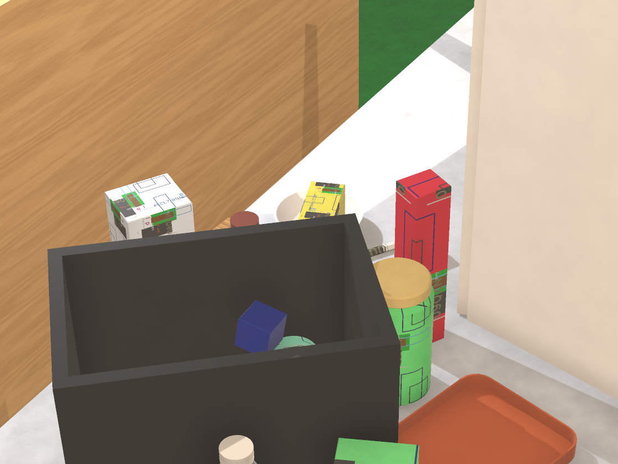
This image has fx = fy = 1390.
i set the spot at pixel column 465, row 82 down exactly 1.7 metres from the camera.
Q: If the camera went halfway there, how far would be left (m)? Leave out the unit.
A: 0.85
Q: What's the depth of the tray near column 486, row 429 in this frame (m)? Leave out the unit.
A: 1.21
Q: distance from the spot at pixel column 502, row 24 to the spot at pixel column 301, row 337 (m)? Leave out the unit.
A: 0.31
